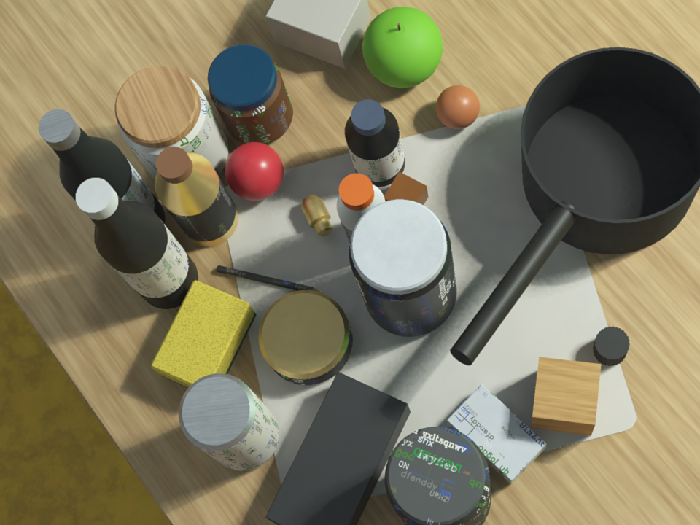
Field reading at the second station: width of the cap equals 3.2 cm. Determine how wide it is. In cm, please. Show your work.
Real size ≈ 3.2 cm (from the question)
There's nothing to calculate: the width is 3.2 cm.
